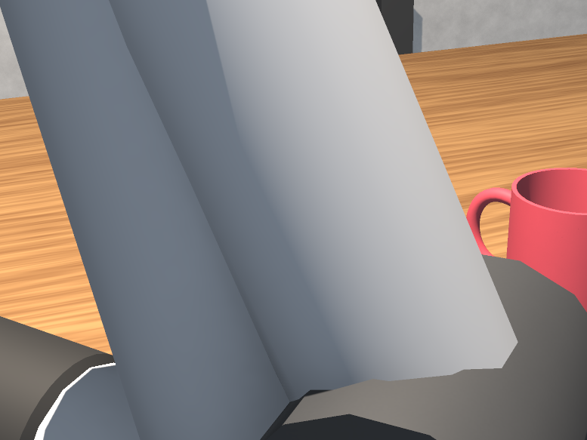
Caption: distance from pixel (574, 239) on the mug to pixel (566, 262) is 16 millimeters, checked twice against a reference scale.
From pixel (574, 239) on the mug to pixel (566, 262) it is 16 millimeters.
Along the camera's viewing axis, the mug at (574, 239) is 512 millimeters out.
